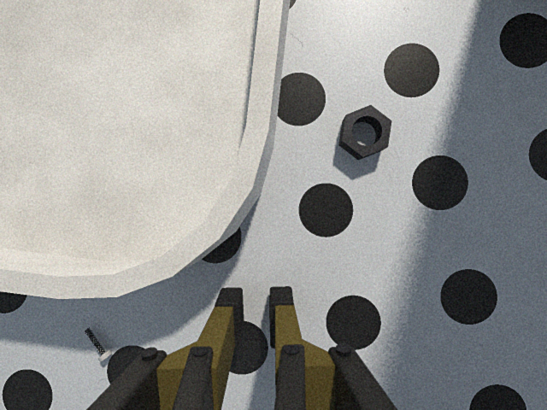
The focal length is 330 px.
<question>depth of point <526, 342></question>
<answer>14.4 centimetres</answer>
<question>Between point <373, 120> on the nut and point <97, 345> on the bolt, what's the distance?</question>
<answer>15.8 centimetres</answer>
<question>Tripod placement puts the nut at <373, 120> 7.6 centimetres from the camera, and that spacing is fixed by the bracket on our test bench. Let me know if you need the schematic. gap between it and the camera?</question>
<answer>7.6 centimetres</answer>
